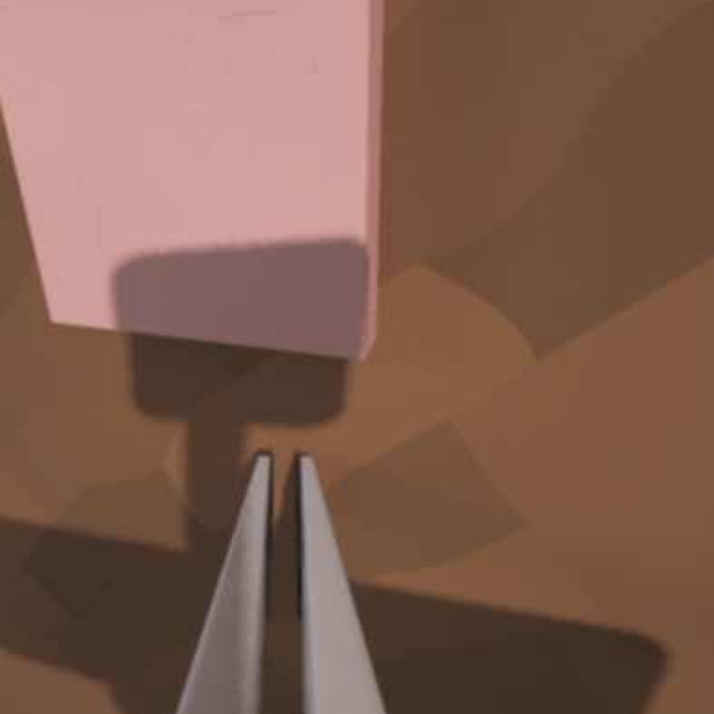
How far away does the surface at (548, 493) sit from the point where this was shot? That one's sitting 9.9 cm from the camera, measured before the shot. 9.9 cm.
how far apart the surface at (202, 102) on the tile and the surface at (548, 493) ~9.2 cm.
